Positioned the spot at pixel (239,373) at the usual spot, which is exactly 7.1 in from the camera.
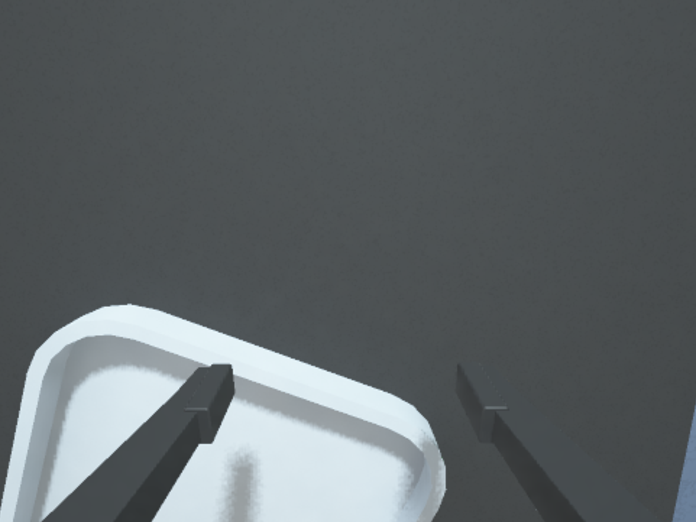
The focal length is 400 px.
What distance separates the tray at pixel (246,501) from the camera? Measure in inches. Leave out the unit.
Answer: 8.5
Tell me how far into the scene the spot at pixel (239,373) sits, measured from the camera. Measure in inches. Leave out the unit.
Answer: 7.1
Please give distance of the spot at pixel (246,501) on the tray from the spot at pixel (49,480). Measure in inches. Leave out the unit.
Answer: 4.3
